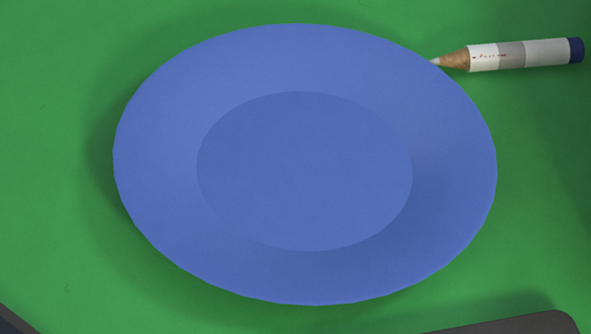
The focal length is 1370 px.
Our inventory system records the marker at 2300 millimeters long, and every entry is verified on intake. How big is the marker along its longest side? Roughly 96 millimeters. The 2300 millimeters figure must have the wrong number or unit.
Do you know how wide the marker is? I'd put it at 16 millimeters.
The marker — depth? Its depth is about 834 millimeters.
